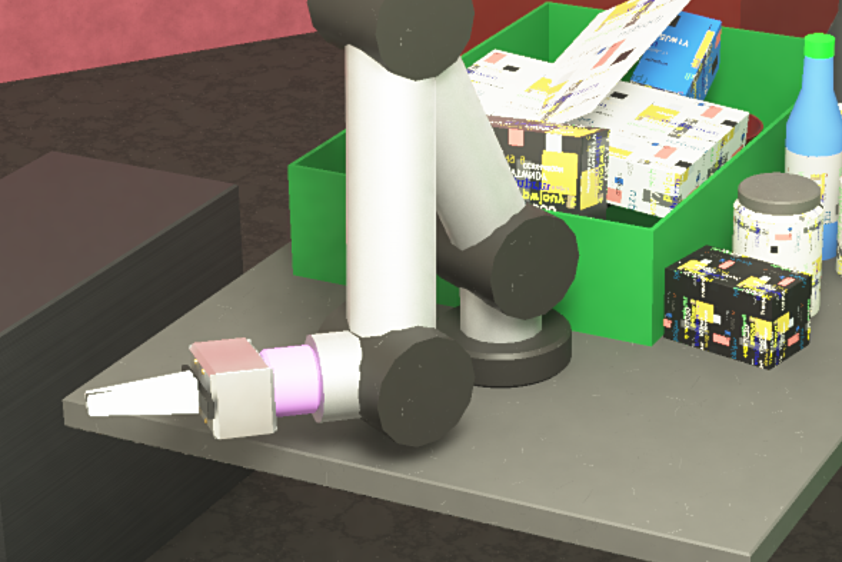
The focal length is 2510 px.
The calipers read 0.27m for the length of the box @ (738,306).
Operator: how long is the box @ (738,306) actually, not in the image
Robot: 0.27m
